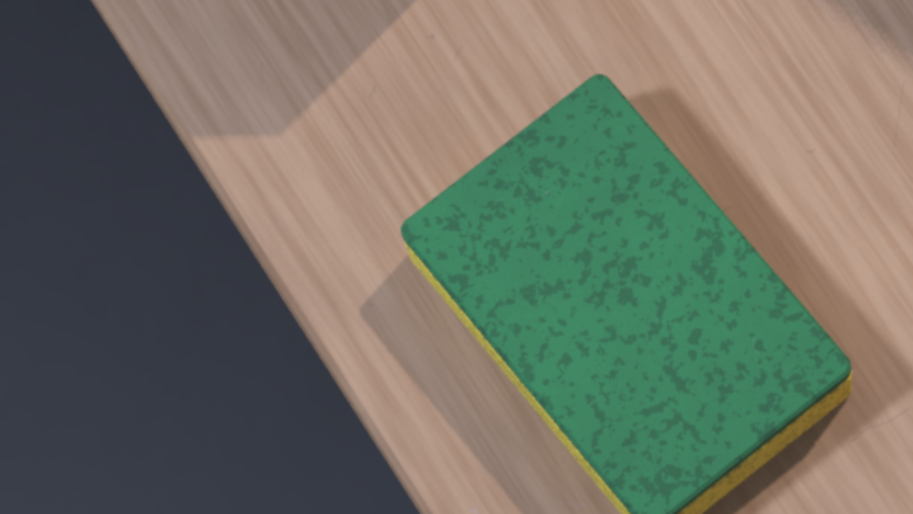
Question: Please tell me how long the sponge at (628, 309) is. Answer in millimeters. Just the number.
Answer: 116

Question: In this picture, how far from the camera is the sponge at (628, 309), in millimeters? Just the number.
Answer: 1142

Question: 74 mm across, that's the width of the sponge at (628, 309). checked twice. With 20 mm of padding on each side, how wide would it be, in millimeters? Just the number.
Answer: 114

